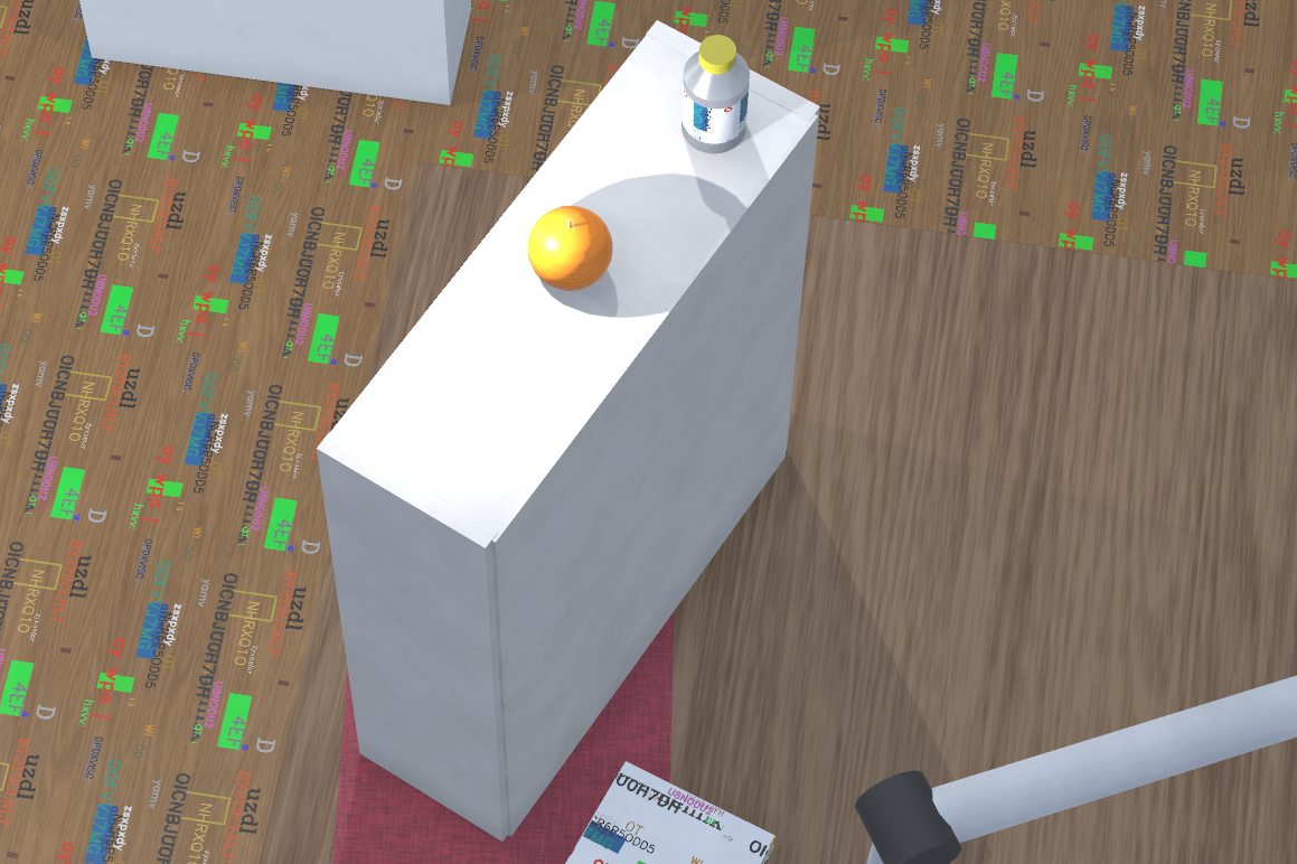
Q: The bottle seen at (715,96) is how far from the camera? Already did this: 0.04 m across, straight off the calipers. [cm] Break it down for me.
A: True span ≈ 4.0 cm (from the question)
Edge pixels: (682, 92), (747, 95)
Span in pixels = √((747 − 682)² + (95 − 92)²) = 65 px
Focal length ≈ 3520 px
Depth = focal length × true span / span in pixels = 3520 × 4.0 / 65 = 216.6 cm
